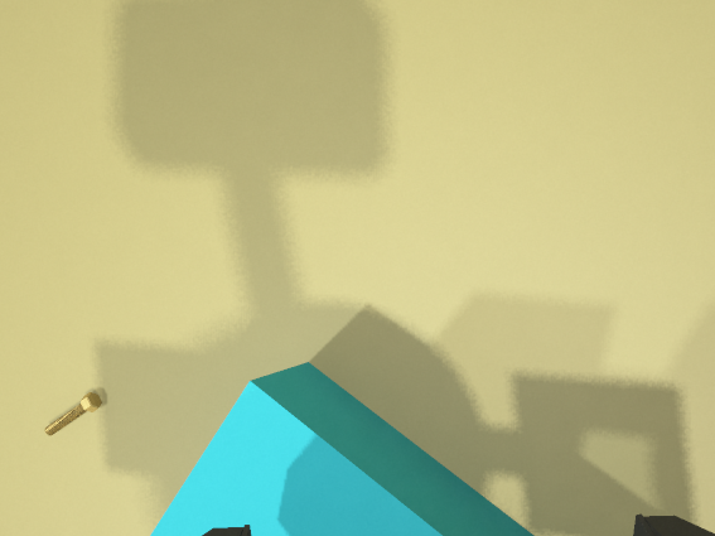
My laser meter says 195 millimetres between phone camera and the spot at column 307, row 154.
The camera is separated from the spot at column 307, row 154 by 195 millimetres.
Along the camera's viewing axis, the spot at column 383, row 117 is 188 millimetres out.
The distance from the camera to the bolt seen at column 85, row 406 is 209 millimetres.
